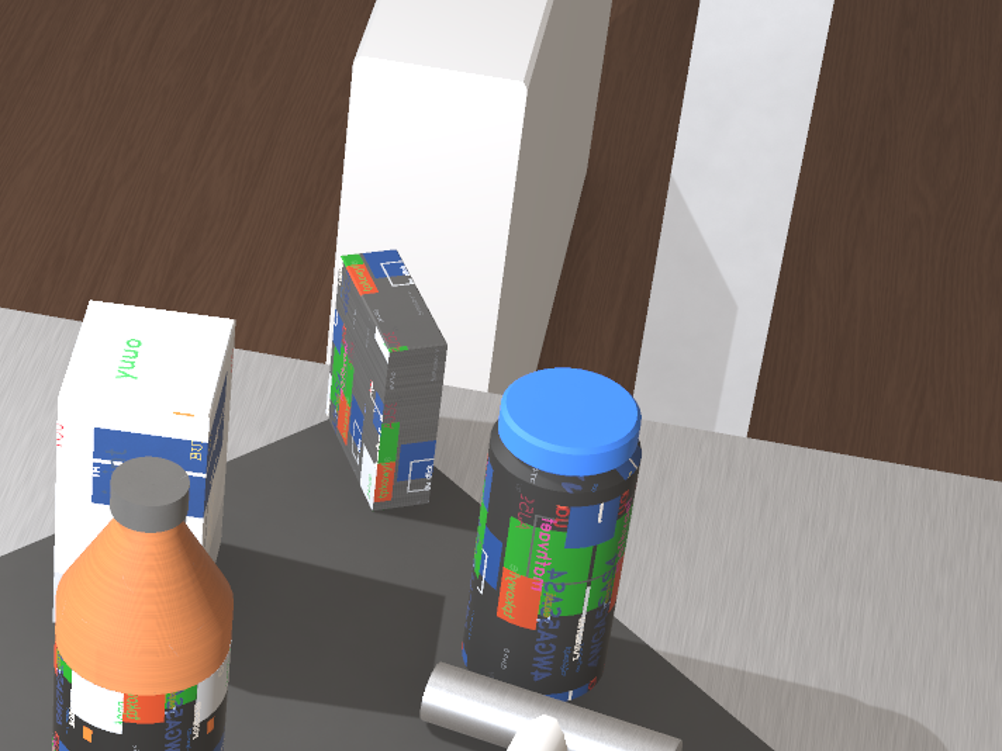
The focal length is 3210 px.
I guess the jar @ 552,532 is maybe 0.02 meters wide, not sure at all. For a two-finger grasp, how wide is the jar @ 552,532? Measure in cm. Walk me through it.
Depth ≈ 136.5 cm
Endpoints: (478, 519), (625, 544)
Size in the image = √((625 − 478)² + (544 − 519)²) = 149 px
Actual size = depth × size in the image / focal length = 136.5 × 149 / 3210 = 6.3 cm
